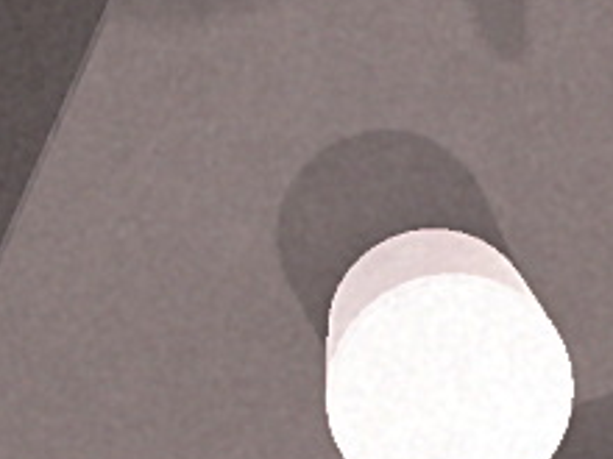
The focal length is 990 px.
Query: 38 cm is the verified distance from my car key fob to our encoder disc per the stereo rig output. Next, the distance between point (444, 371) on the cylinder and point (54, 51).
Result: Measured point to point, point (444, 371) on the cylinder and point (54, 51) are 93.5 cm apart.
